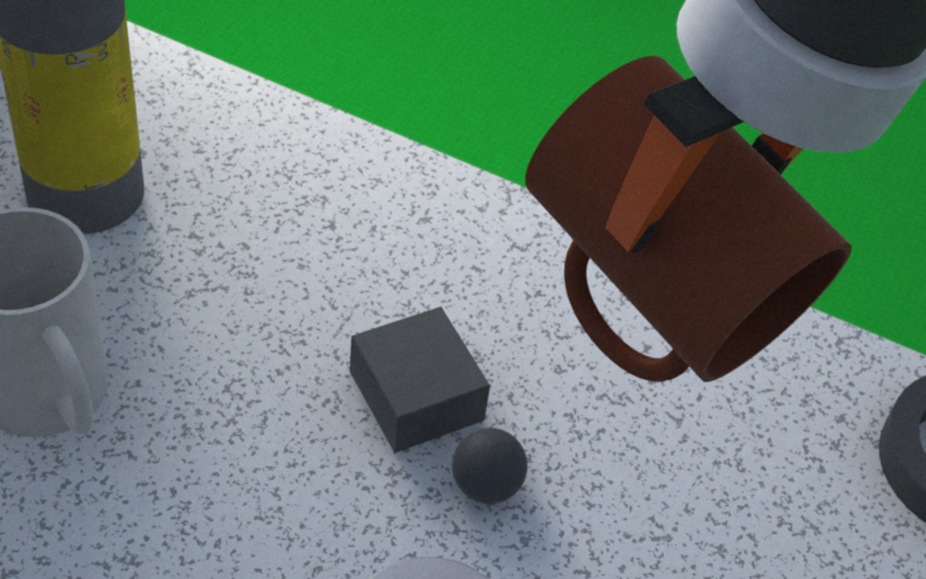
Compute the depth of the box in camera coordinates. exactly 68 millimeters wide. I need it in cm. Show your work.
Physical size ≈ 6.8 cm (as stated)
Edges: (364, 397), (472, 358)
Size in the image = √((472 − 364)² + (397 − 358)²) = 115 px
Focal length ≈ 1470 px
Depth = focal length × physical size ÷ size in the image = 1470 × 6.8 ÷ 115 = 86.9 cm
